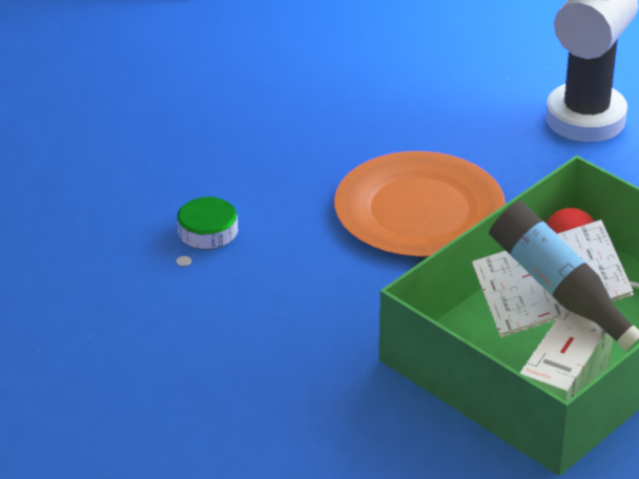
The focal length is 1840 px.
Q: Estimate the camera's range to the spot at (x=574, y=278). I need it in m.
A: 2.3 m
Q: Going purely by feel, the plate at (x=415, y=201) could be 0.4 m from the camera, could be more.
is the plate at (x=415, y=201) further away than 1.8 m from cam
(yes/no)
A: Yes
